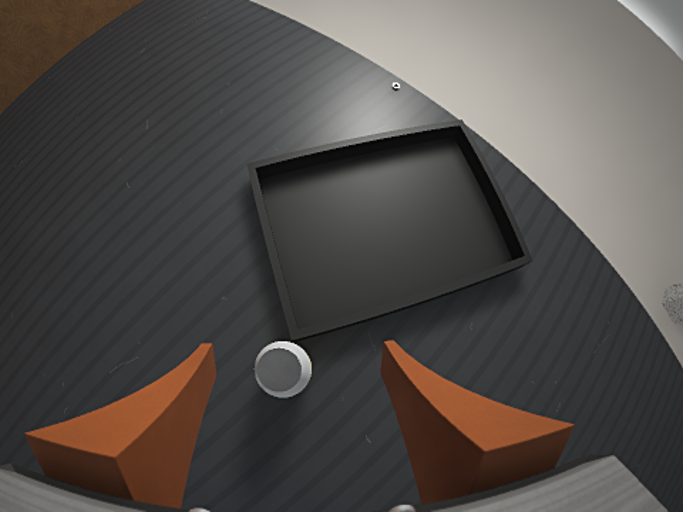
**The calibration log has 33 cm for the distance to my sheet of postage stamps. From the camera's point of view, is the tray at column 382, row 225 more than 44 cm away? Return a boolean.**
false

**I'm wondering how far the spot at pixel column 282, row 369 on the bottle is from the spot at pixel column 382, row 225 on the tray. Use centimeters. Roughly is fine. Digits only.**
19

